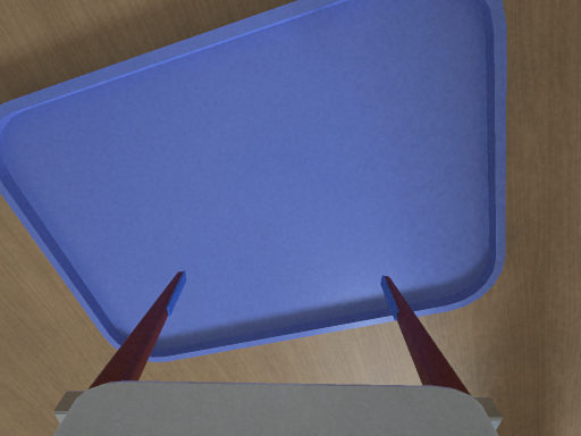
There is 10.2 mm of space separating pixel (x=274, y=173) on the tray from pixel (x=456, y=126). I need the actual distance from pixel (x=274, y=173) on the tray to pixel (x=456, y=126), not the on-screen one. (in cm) About 10.2 centimetres, going by the photo. Is 10.2 mm a typo?
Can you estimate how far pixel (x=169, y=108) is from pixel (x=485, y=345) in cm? 27.3 centimetres
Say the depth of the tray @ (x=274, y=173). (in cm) 18.2 centimetres
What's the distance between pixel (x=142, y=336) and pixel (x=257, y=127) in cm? 11.6 centimetres
